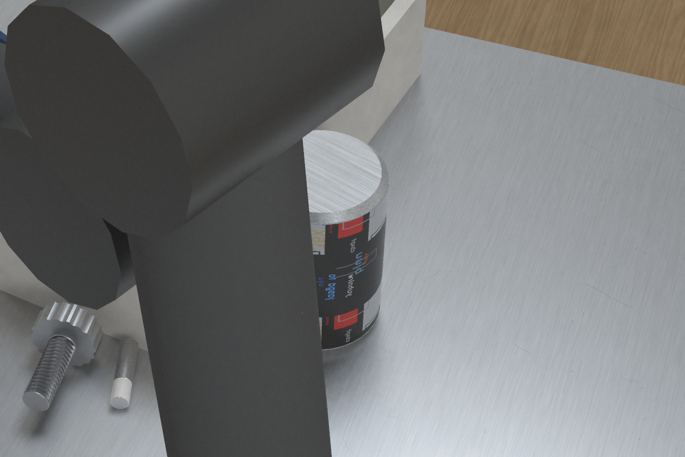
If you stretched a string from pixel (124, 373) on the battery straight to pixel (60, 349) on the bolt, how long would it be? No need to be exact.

4 centimetres.

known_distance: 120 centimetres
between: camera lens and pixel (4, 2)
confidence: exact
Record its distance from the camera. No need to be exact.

120 centimetres.

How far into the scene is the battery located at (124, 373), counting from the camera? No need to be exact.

96 centimetres.

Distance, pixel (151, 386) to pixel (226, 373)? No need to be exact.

48 centimetres.

